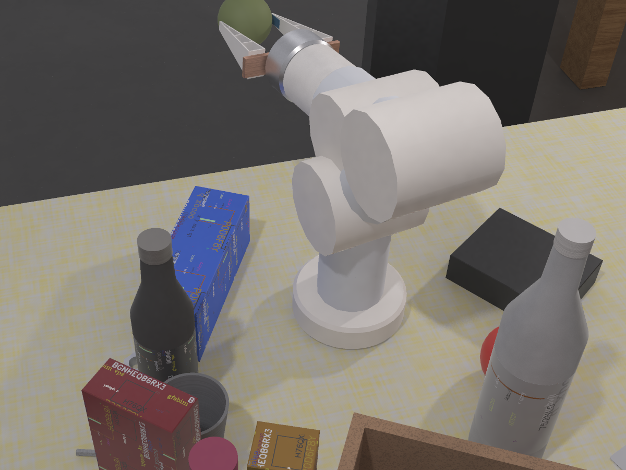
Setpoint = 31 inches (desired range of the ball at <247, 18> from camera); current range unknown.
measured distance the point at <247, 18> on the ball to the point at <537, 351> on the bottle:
20.9 inches
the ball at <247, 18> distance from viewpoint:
41.2 inches
